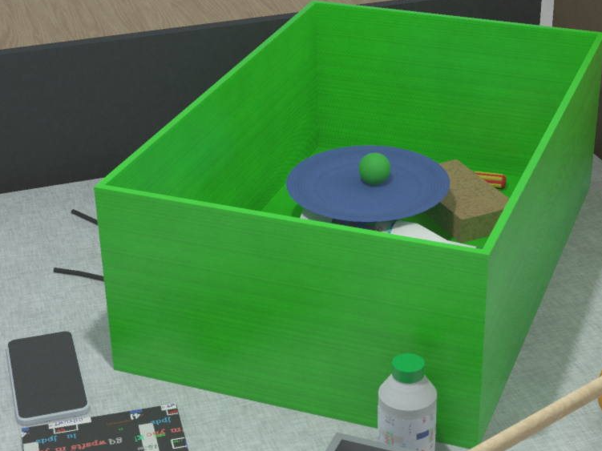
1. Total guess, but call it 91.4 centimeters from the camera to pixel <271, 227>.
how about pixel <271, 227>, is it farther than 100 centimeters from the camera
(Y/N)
Y.
